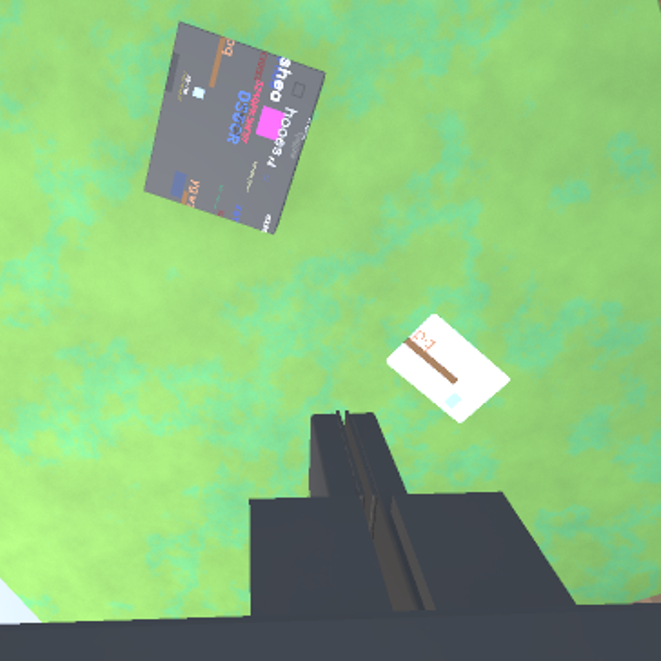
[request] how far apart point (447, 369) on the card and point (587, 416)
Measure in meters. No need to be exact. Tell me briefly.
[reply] Approximately 0.12m.
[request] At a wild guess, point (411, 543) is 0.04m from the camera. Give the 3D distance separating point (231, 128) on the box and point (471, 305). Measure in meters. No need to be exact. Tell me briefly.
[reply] Straight line: 0.22m.
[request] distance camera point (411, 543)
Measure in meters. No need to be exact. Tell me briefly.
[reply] Depth: 0.06m.
